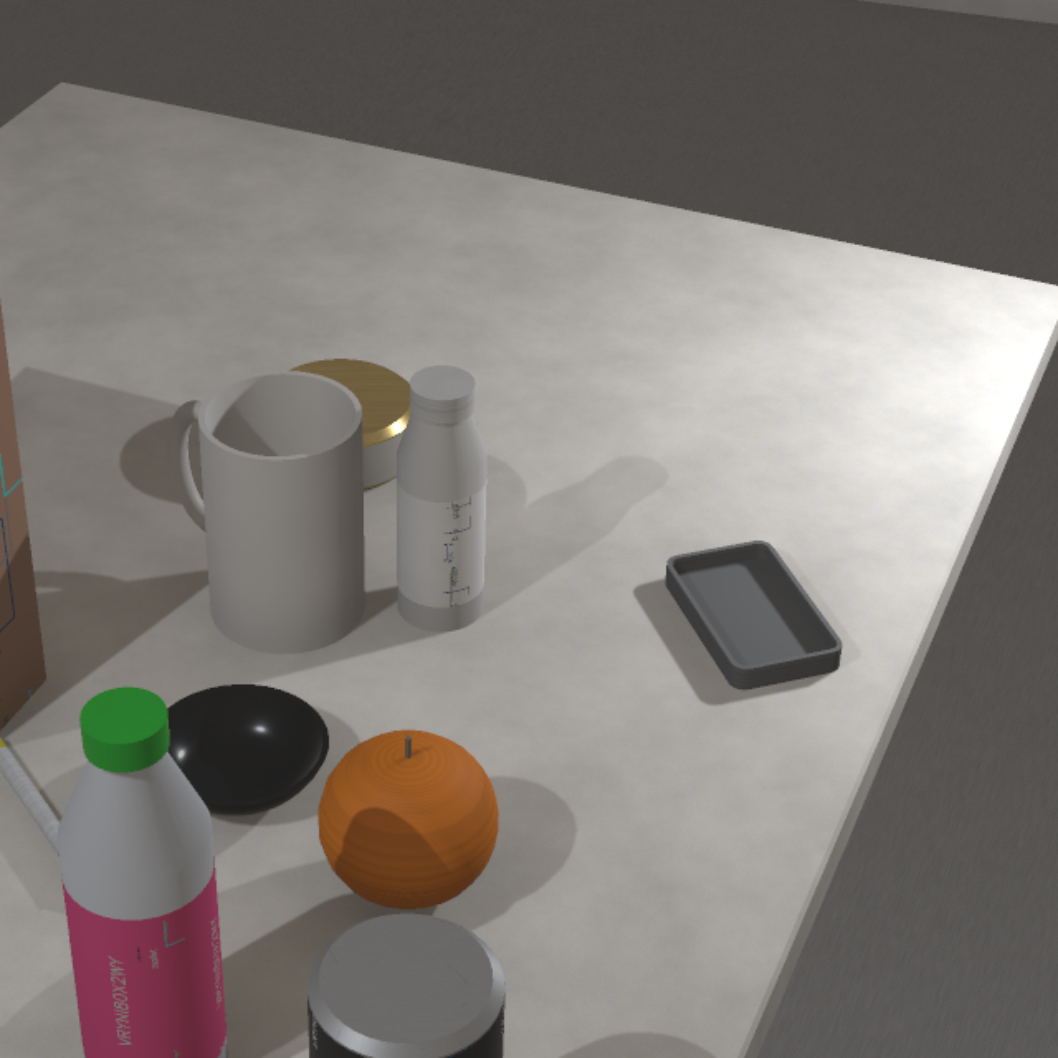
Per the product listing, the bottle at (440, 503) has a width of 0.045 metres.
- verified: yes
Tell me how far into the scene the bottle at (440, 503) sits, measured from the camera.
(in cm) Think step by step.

Actual span ≈ 4.5 cm, as given
Edge pixels: (397, 498), (485, 498)
Apparent span = 485 - 397 = 88 px
Focal length ≈ 2290 px
Depth = focal length * actual span / apparent span = 2290 * 4.5 / 88 = 117.1 cm
